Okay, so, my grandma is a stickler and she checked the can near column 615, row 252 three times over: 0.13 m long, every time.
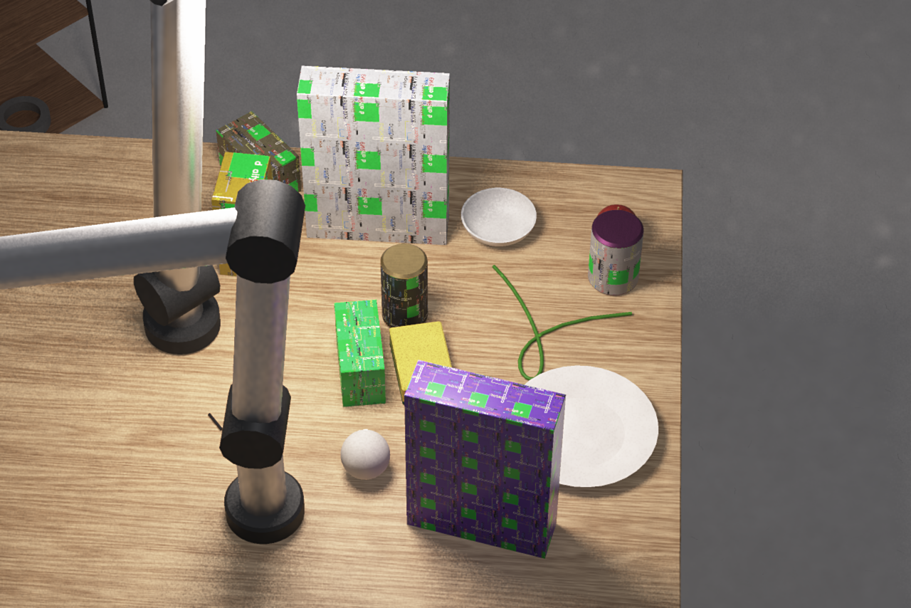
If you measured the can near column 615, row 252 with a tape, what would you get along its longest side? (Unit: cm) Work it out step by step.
Actual size ~ 13.0 cm (given)
No estimate is needed, so the answer is 13.0 cm.
